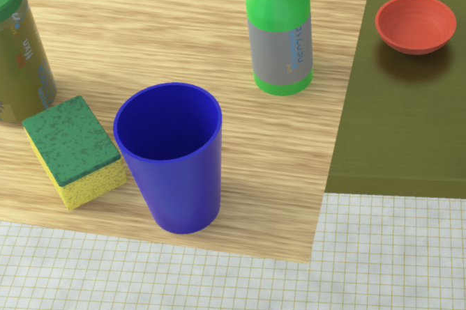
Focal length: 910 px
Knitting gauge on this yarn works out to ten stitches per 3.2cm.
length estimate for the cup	12.6cm.
